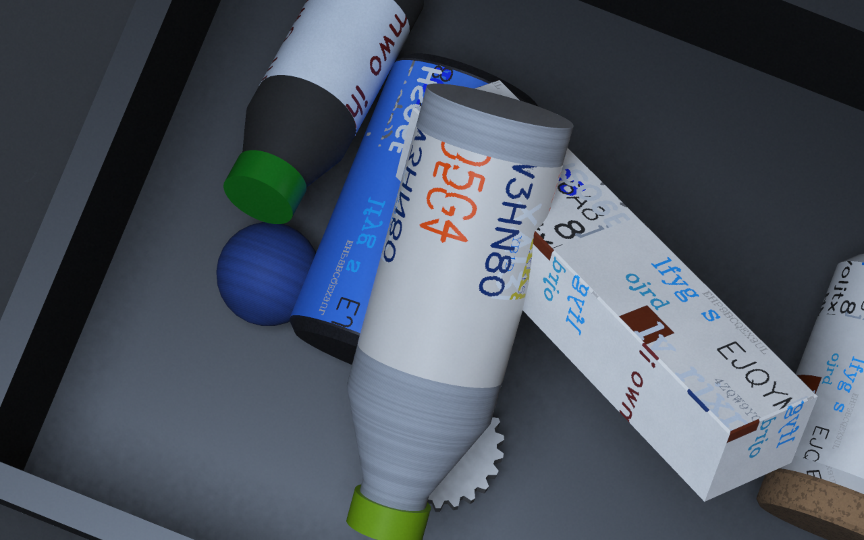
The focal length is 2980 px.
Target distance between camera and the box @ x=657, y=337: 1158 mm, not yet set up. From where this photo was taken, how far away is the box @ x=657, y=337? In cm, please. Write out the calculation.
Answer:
Actual size ≈ 5.5 cm
Edge pixels: (596, 388), (702, 282)
Apparent size = √((702 − 596)² + (388 − 282)²) = 150 px
Depth = focal length × actual size / apparent size = 2980 × 5.5 / 150 = 109.3 cm
